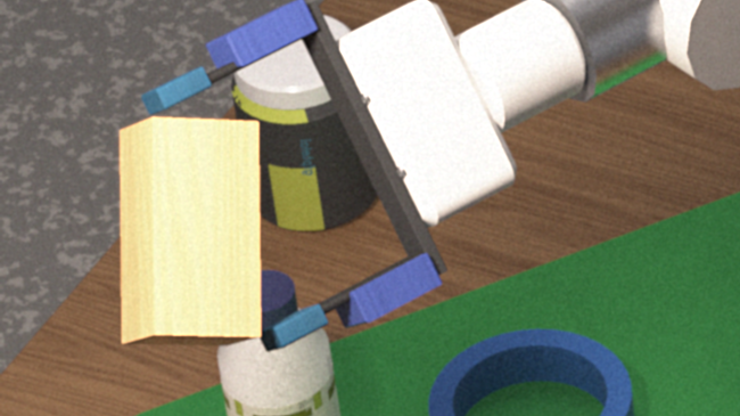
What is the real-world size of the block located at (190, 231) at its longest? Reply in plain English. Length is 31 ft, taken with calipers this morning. 31 ft can't be right. It looks like about 0.3 ft.
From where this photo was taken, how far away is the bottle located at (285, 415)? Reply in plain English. About 8.7 ft.
